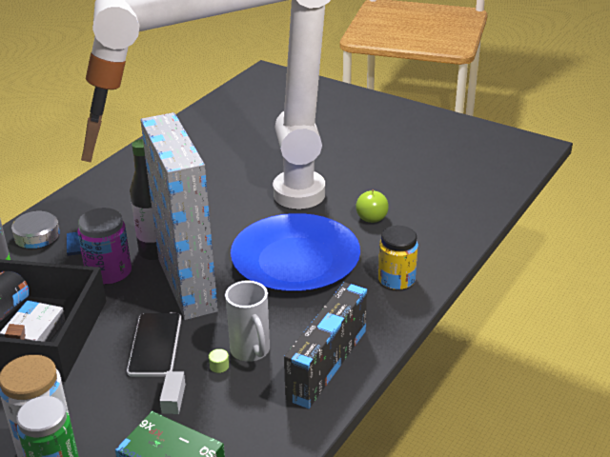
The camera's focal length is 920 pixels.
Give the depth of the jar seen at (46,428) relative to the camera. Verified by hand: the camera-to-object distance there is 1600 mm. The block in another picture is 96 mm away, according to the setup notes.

1600 mm

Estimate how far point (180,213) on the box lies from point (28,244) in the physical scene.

594 mm

